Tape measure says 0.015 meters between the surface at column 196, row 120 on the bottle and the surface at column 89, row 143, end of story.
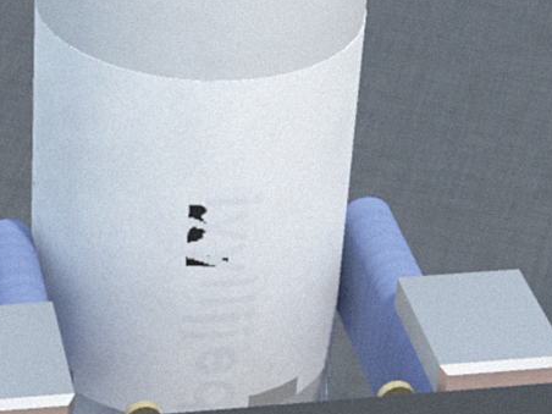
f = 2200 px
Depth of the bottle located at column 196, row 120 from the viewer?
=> around 0.262 meters
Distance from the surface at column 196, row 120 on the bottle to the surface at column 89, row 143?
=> 0.015 meters
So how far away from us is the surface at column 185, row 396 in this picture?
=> around 0.284 meters
